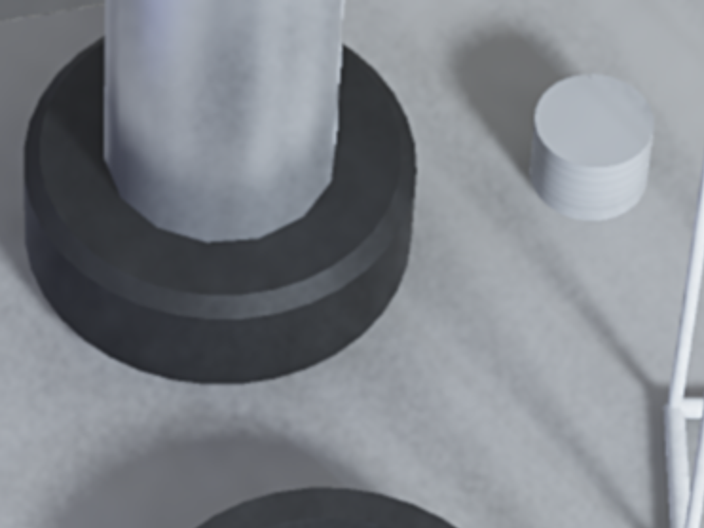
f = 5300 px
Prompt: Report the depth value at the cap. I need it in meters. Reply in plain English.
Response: 1.3 metres.

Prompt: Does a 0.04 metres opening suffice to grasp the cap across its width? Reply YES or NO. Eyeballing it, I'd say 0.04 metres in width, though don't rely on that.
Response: YES

